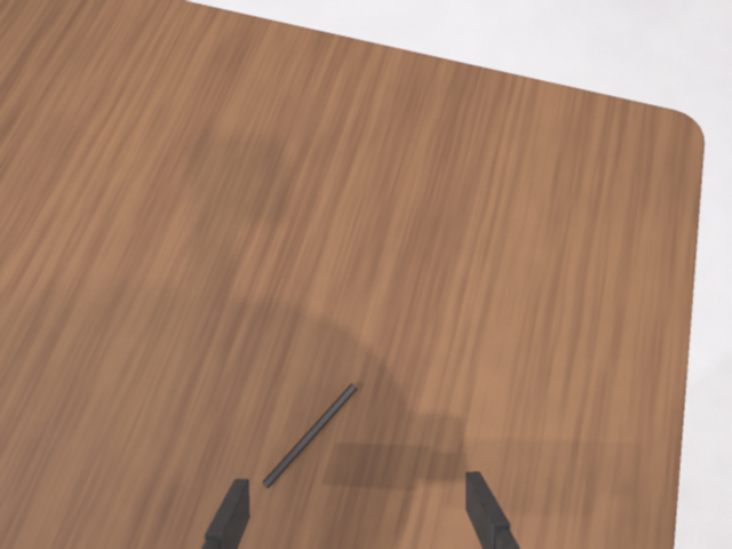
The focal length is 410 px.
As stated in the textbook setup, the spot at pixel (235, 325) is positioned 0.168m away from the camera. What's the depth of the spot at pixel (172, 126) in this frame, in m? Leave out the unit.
0.195
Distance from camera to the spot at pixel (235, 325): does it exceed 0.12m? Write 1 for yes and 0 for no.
1
